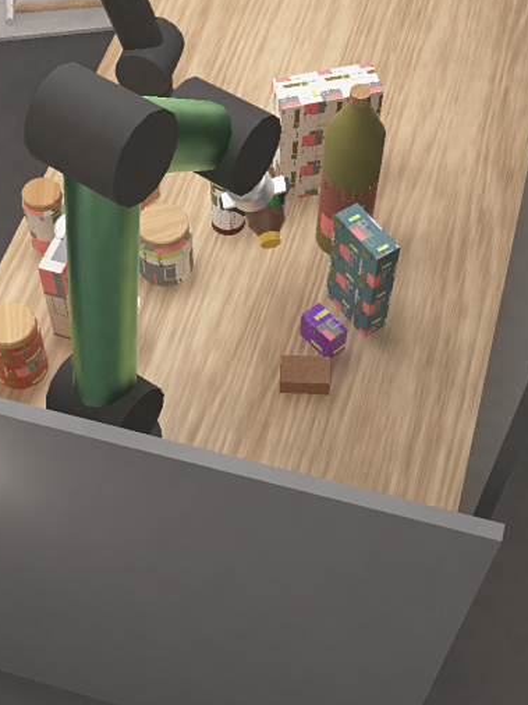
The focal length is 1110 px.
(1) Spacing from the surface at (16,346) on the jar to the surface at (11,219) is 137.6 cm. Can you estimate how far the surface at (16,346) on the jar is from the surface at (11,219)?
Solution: It comes to 137.6 cm.
